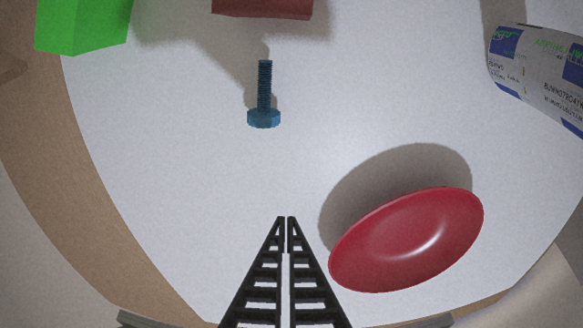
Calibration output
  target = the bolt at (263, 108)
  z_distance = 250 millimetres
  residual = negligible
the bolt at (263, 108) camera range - 250 millimetres
